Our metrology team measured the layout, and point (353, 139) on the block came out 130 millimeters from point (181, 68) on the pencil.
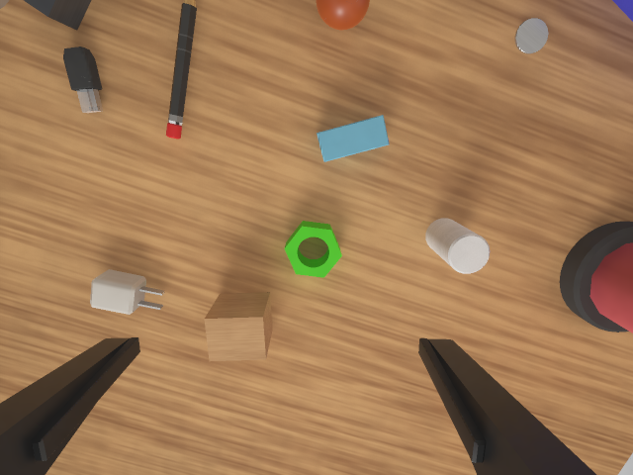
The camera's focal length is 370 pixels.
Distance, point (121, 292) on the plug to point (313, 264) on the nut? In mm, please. I get 149 millimeters.
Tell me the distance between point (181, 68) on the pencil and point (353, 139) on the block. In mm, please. From what you told me, 130 millimeters.
